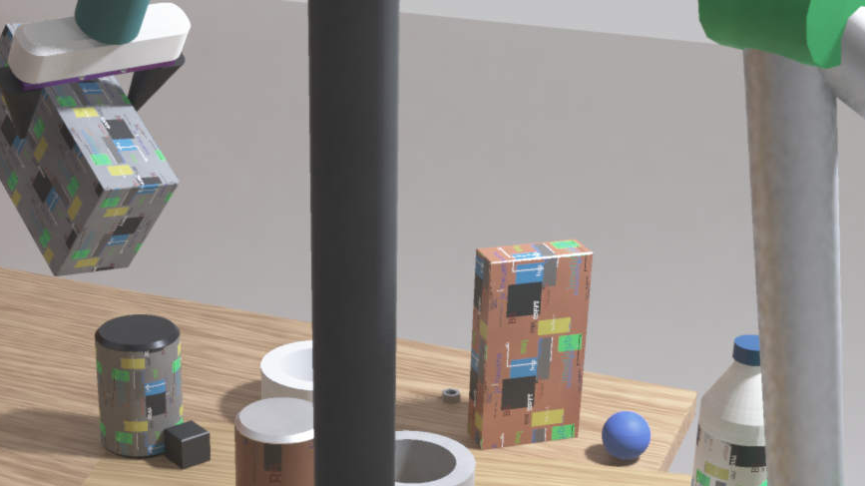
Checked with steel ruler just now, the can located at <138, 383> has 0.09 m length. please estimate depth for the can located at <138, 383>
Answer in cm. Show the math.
True span: about 9.0 cm (as stated)
Endpoints: (136, 314), (142, 458)
Apparent span = sqrt((142 - 136)^2 + (458 - 314)^2) = 144 px
Focal length: about 1580 px
Distance from the camera = focal length * true span / apparent span = 1580 * 9.0 / 144 = 98.8 cm
